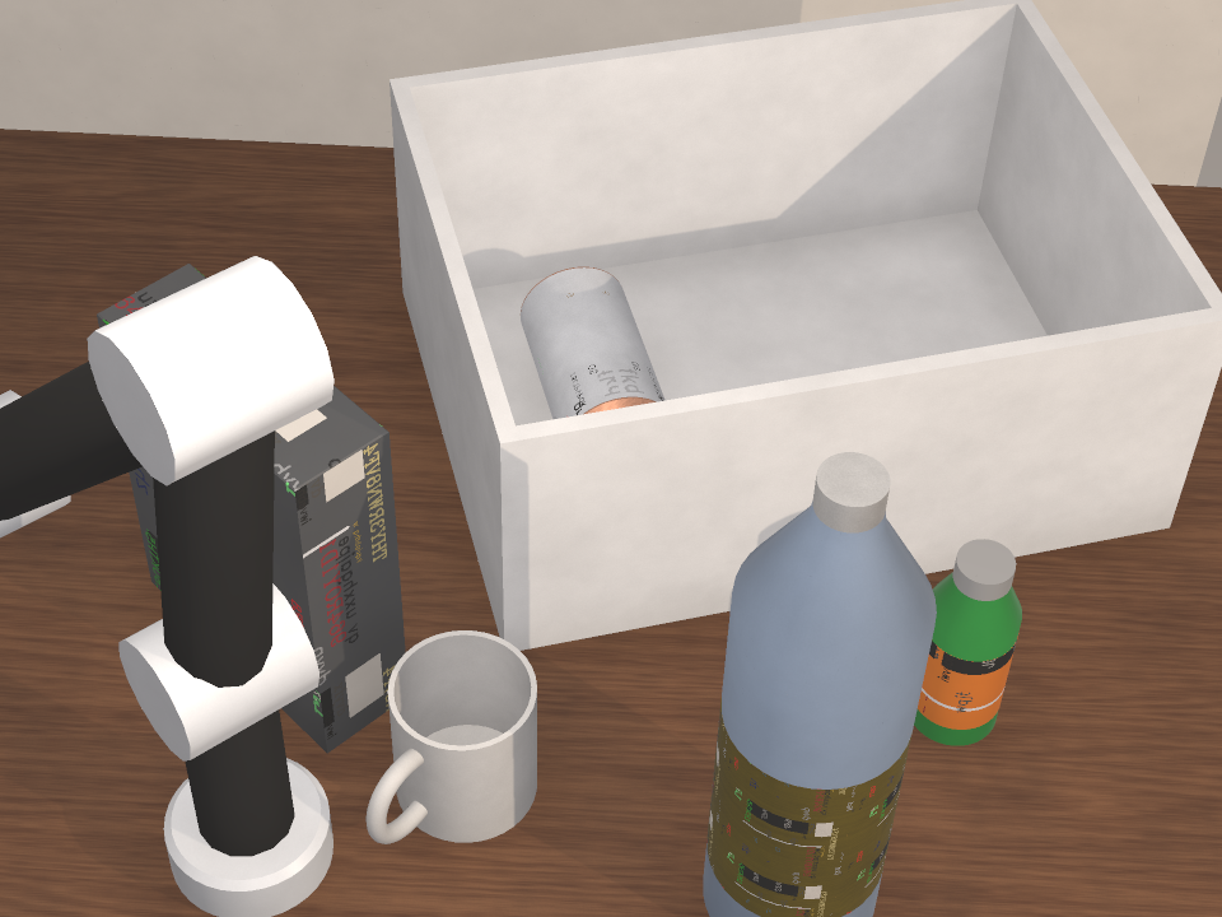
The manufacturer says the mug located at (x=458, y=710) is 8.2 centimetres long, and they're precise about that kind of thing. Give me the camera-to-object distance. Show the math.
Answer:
Actual size ≈ 8.2 cm, as given
Endpoints: (451, 632), (451, 841)
Apparent size = 841 - 632 = 209 px
Focal length ≈ 2180 px
Distance = focal length * actual size / apparent size = 2180 * 8.2 / 209 = 85.5 cm
